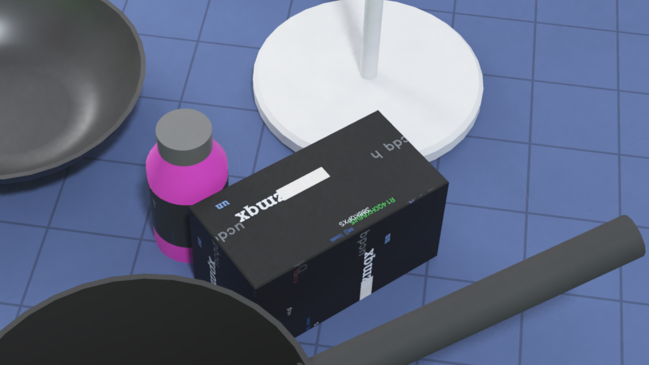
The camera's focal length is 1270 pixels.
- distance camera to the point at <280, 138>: 79cm.
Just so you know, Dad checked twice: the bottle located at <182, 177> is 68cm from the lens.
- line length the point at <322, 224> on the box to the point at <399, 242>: 6cm.
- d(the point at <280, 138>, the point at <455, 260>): 14cm.
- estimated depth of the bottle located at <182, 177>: 68cm.
